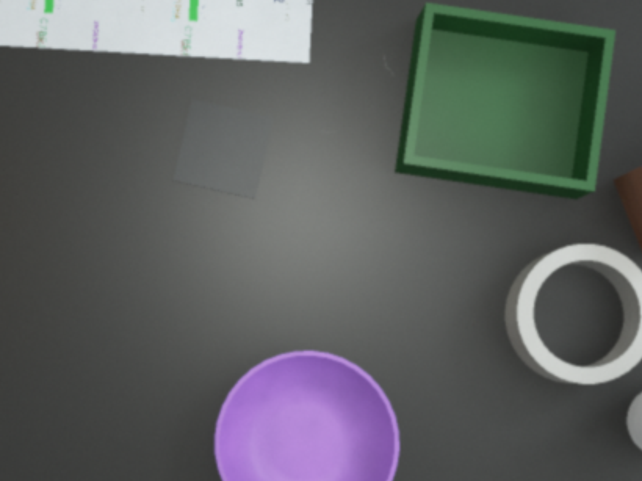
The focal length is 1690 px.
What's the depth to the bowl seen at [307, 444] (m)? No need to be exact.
Approximately 1.2 meters.

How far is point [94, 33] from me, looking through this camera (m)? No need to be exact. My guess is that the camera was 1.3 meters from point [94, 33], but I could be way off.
Approximately 1.2 meters.

